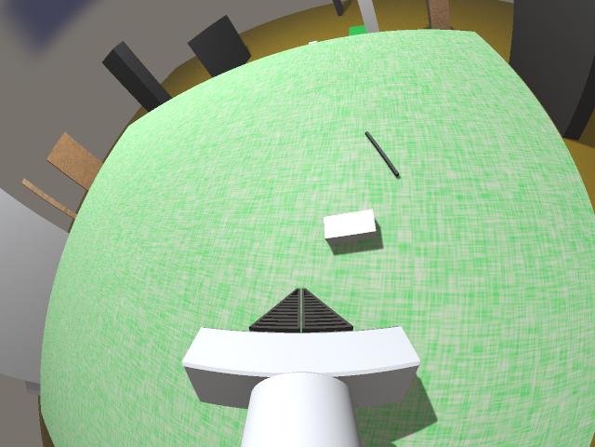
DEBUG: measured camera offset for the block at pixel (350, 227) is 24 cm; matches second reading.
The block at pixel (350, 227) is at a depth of 24 cm.
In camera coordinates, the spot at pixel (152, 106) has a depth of 224 cm.
